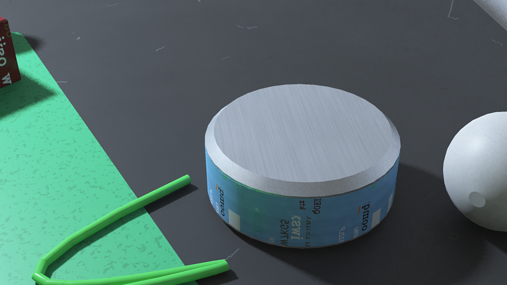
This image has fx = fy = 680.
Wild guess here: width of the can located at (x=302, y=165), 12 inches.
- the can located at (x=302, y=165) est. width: 3 inches
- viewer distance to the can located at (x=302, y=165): 11 inches
